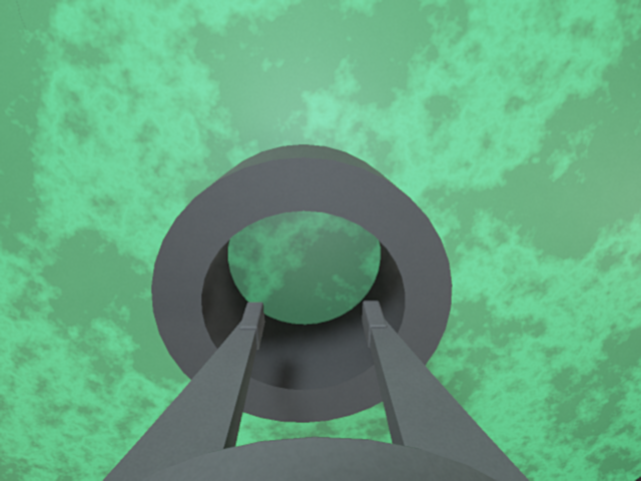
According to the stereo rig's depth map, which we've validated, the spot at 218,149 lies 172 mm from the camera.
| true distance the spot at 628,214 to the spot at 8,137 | 317 mm. |
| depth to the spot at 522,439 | 247 mm. |
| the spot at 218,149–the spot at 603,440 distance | 321 mm. |
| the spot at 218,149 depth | 172 mm. |
